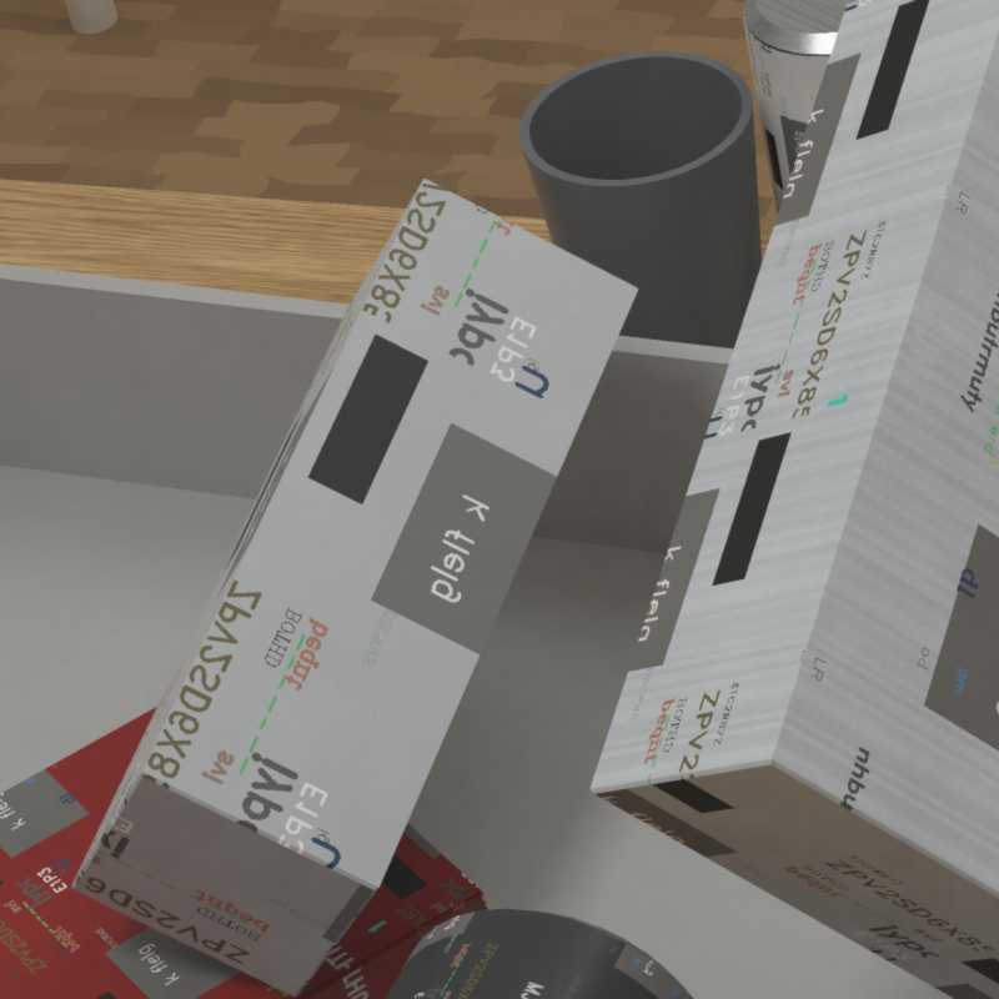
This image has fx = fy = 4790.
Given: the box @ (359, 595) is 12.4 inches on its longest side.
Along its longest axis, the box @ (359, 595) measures 12.4 inches.
